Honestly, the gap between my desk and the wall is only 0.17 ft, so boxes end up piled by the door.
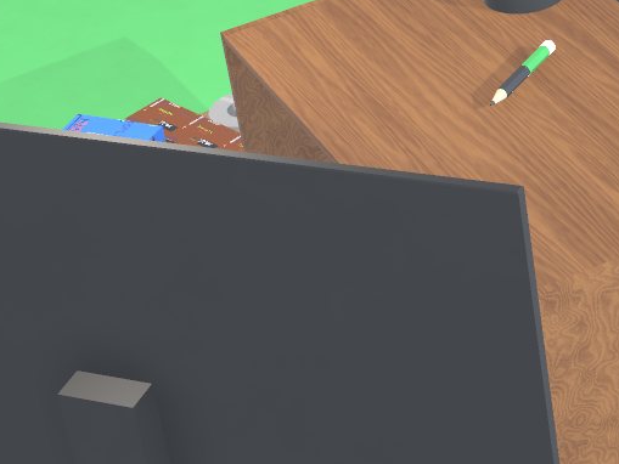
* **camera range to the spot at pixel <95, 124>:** 7.5 ft
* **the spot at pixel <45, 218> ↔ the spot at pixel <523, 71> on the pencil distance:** 1.4 ft
